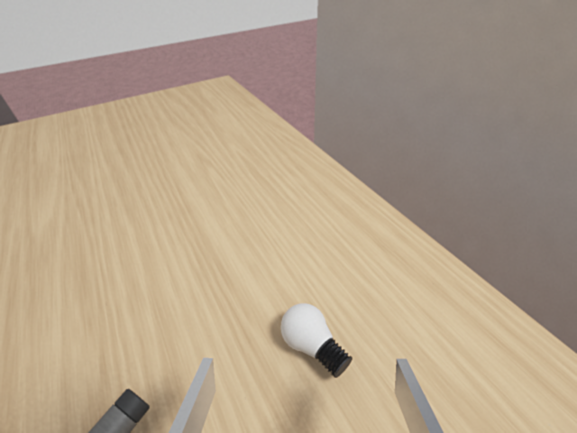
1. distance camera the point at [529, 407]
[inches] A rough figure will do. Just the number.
7
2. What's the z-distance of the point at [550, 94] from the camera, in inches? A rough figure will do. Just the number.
14
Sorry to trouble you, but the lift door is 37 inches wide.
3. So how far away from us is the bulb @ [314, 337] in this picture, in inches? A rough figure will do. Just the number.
8
